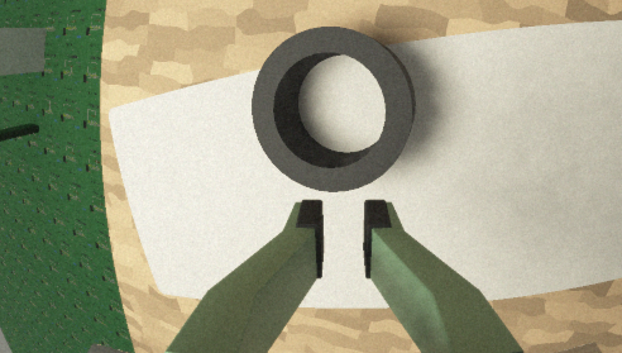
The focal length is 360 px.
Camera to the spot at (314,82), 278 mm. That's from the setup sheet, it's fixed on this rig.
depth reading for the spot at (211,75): 306 mm.
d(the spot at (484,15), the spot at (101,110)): 395 mm.
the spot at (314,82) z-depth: 278 mm.
